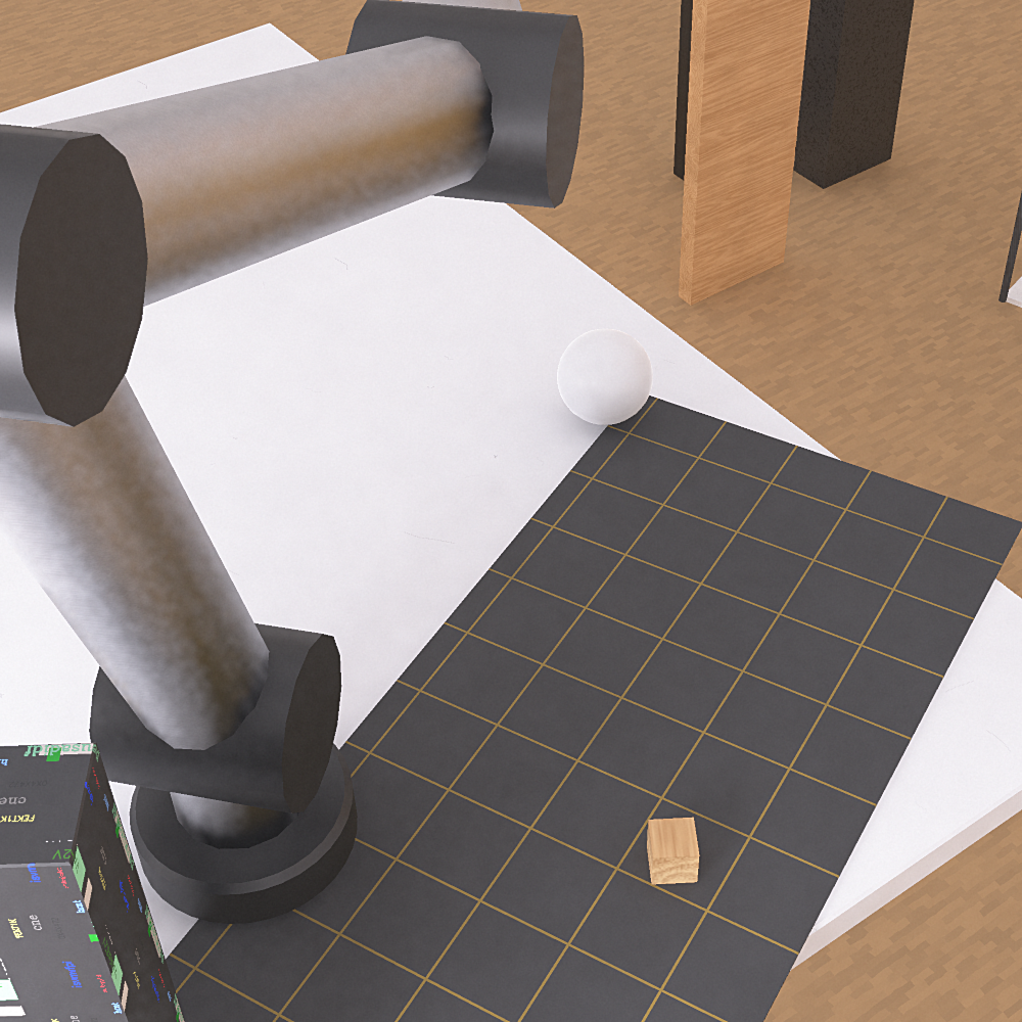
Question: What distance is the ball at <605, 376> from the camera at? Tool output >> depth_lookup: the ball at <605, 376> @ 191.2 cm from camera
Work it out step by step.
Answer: Depth = 191.2 cm (as stated)
Answer: 191.2 cm
